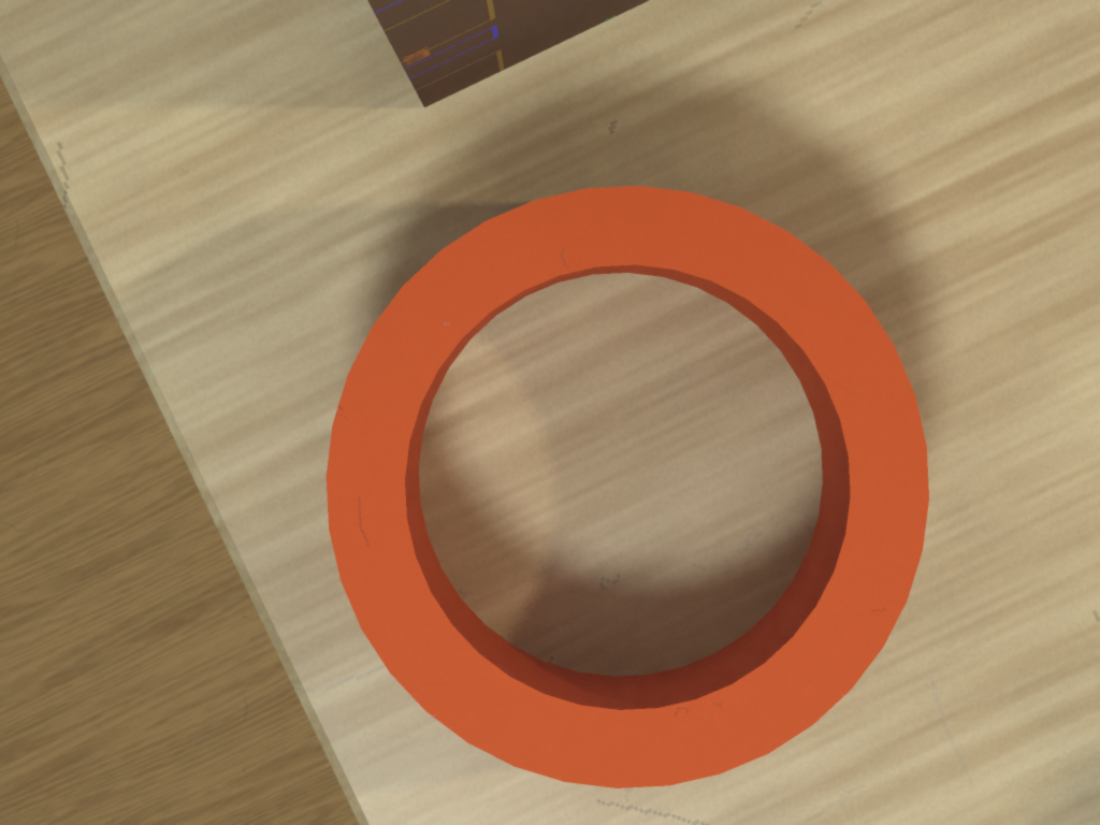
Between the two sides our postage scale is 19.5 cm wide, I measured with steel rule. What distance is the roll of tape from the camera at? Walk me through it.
Real span ≈ 10.2 cm
Edges: (388, 307), (867, 667)
Span in the image = √((867 − 388)² + (667 − 307)²) = 599 px
Focal length ≈ 2730 px
Depth = focal length × real span / span in the image = 2730 × 10.2 / 599 = 46.5 cm
